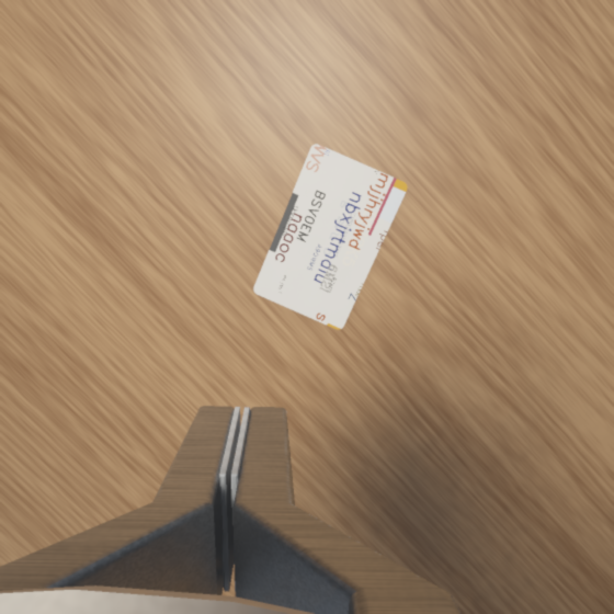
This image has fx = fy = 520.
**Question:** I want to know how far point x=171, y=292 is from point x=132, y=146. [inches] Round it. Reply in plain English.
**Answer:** Measured in 3D, the distance from point x=171, y=292 to point x=132, y=146 is 3 inches.

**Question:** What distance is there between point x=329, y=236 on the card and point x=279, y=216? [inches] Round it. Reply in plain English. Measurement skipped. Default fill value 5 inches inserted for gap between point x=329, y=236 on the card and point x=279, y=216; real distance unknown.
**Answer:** The segment joining point x=329, y=236 on the card and point x=279, y=216 has a length of 1 inch.

